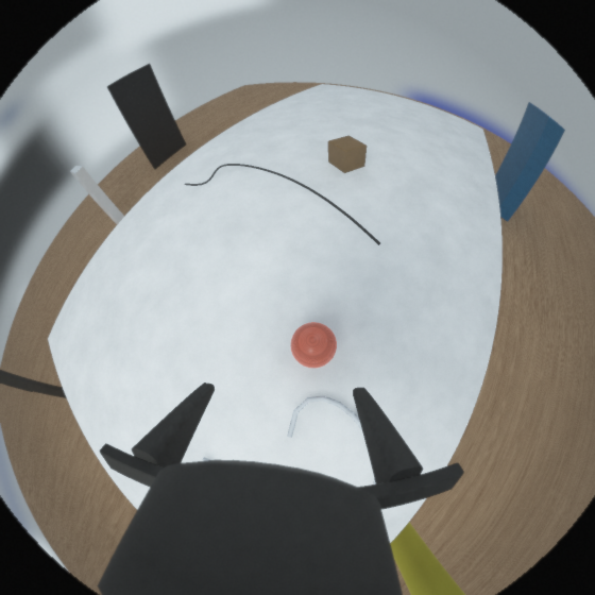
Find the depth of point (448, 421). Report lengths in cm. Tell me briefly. The camera depth at point (448, 421) is 15.7 centimetres.
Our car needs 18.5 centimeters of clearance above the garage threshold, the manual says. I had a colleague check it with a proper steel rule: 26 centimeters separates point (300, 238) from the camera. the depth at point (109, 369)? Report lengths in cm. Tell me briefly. The camera depth at point (109, 369) is 21.5 centimetres.
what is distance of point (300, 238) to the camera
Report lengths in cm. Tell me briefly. The z-distance from the camera to point (300, 238) is 26 centimetres.
